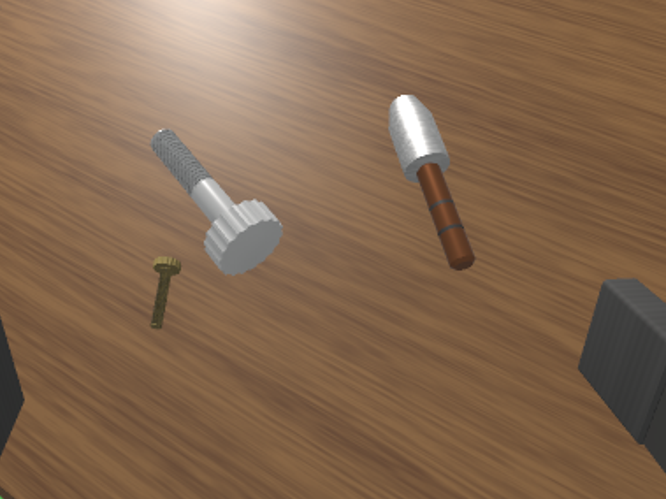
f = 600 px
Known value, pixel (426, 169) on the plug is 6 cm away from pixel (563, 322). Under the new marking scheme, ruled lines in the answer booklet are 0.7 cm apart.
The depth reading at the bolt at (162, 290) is 18 cm.
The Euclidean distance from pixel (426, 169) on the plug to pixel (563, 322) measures 6 cm.
